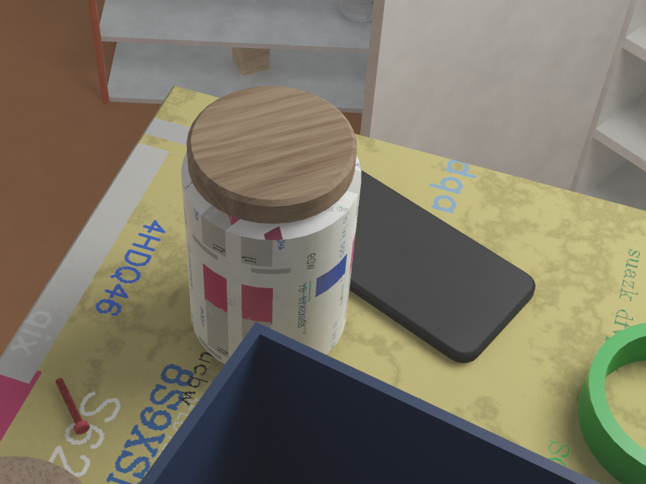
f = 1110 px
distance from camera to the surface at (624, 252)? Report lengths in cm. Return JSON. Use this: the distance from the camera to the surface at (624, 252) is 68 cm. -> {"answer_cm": 68}
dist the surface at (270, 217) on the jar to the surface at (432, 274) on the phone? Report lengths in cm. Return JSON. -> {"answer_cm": 16.9}
